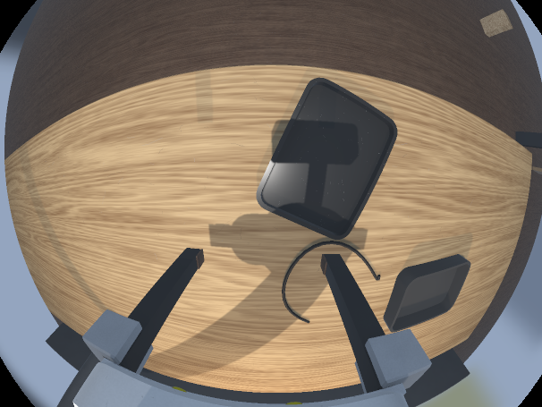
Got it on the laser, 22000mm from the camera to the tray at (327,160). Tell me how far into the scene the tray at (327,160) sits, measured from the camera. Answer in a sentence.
That 22000mm doesn't fit this picture. I'd estimate 208mm.
